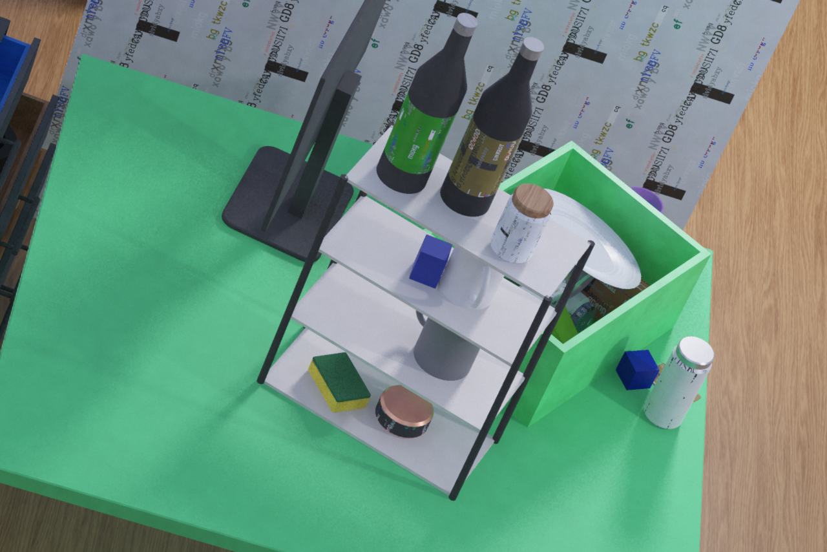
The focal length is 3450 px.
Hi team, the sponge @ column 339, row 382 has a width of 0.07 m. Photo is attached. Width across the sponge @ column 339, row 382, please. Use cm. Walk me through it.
Real size = 7.0 cm (your figure)
So the width is 7.0 cm.
